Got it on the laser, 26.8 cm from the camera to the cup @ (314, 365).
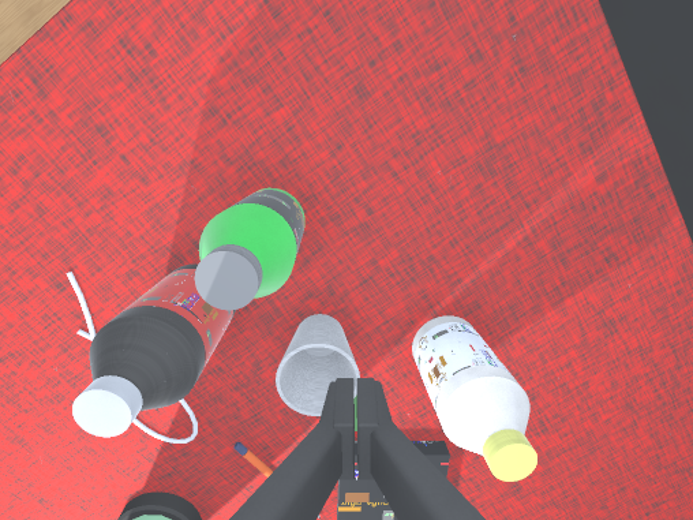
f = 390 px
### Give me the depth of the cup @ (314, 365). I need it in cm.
26.8

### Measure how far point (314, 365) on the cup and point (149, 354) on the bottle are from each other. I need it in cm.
12.3

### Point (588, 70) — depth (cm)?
23.8

